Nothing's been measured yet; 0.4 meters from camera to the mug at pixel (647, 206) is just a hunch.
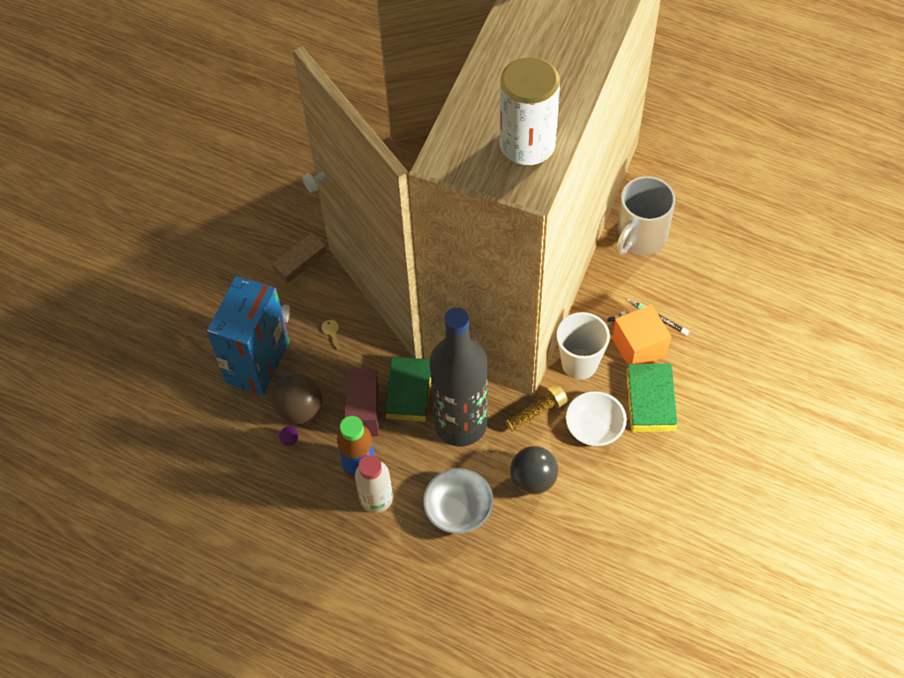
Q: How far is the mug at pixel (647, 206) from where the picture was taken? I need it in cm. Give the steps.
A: True size ≈ 11.8 cm
Endpoints: (639, 254), (651, 176)
Size in the image = √((651 − 639)² + (254 − 176)²) = 79 px
Focal length ≈ 1370 px
Distance from the camera = focal length × true size / size in the image = 1370 × 11.8 / 79 = 204.6 cm
